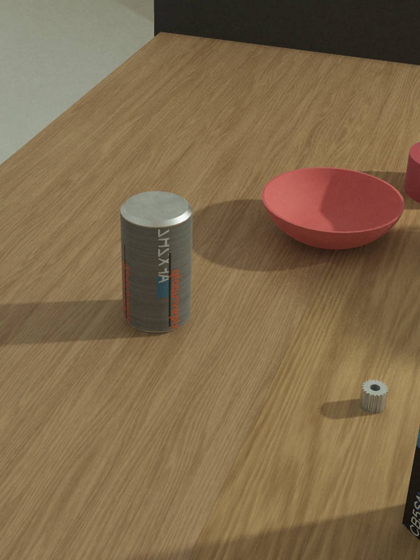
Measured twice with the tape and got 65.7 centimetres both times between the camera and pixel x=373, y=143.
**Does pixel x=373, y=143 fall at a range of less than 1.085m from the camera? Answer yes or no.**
yes

